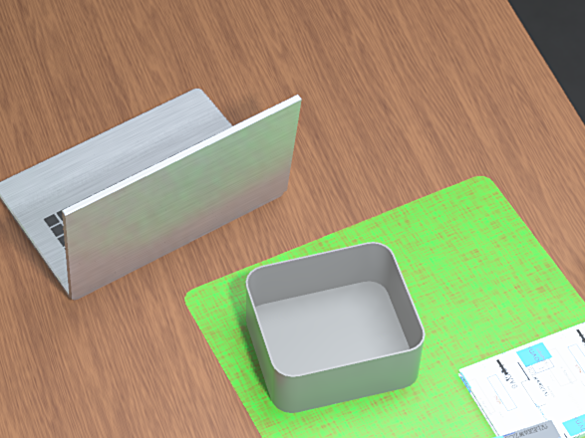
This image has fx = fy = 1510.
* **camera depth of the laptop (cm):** 180
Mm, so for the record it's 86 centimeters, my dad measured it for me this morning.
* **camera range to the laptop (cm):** 86
